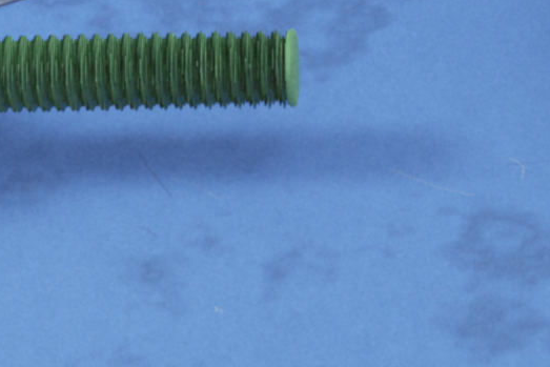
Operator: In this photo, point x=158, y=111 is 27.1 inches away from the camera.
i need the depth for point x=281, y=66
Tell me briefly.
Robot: Seen from the camera, point x=281, y=66 lies at a depth of 25.6 inches.
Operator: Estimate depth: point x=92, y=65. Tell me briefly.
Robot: Relative to the camera, point x=92, y=65 sits at a depth of 25.8 inches.
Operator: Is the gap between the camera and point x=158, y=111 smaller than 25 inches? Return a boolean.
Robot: False
